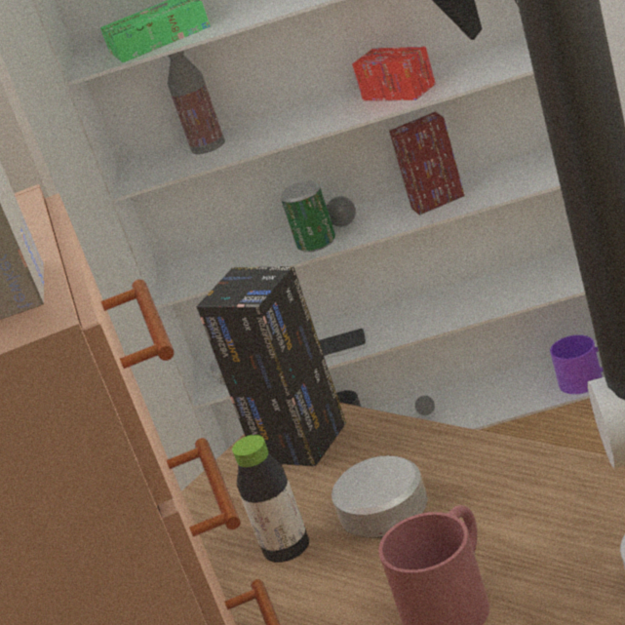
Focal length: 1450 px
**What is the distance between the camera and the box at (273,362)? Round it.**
roughly 140 centimetres

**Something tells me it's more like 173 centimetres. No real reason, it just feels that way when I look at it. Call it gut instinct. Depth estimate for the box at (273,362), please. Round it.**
roughly 140 centimetres

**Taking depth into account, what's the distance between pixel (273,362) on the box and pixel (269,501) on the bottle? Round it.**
roughly 15 centimetres

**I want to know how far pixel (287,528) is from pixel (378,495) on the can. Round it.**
roughly 9 centimetres

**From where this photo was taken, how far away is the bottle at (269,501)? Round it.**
roughly 130 centimetres

